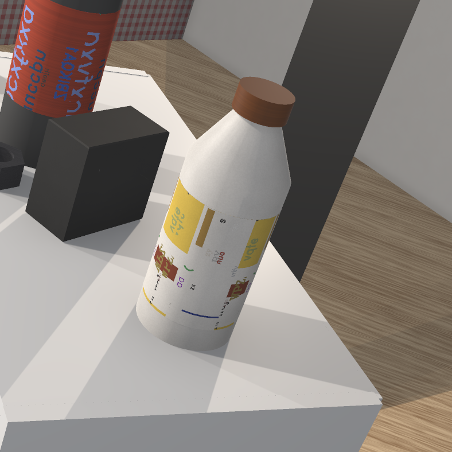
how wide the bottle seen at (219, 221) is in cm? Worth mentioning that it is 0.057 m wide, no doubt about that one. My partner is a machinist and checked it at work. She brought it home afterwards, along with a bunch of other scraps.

5.7 cm

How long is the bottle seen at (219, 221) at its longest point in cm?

15.7 cm

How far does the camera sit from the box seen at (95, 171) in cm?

59.6 cm

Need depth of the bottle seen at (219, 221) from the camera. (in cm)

51.7 cm

